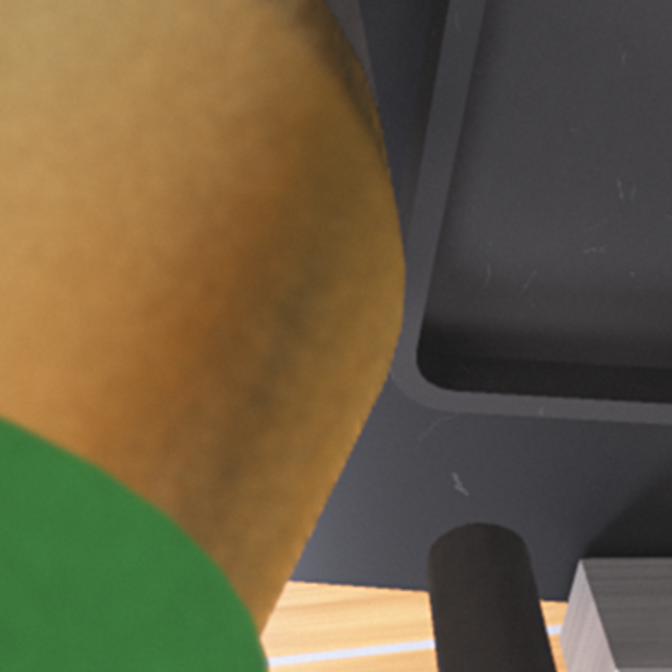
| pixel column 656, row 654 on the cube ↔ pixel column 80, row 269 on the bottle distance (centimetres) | 17 |
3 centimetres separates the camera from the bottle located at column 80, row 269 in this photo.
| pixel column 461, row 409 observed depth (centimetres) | 16 |
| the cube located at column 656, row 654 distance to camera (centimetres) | 19 |
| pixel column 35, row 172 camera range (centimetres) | 3 |
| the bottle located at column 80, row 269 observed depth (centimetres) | 3 |
